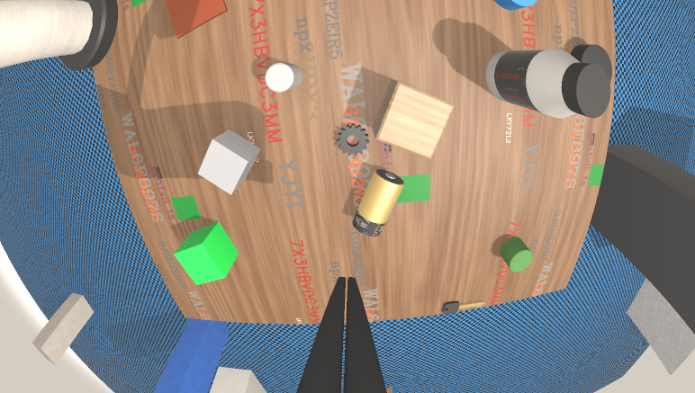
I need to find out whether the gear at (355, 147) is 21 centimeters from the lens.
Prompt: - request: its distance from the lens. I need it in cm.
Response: Measured from the camera, the gear at (355, 147) is 21.9 cm away.

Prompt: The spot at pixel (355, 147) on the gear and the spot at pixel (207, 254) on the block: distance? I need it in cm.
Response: Between the spot at pixel (355, 147) on the gear and the spot at pixel (207, 254) on the block, the distance is 15.7 cm.

